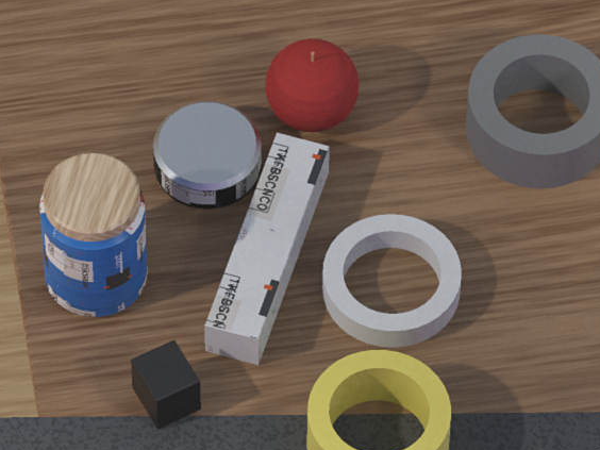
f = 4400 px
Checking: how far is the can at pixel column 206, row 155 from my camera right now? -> 3.45 m
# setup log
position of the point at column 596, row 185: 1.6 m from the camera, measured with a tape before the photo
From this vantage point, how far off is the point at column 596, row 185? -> 1.6 m
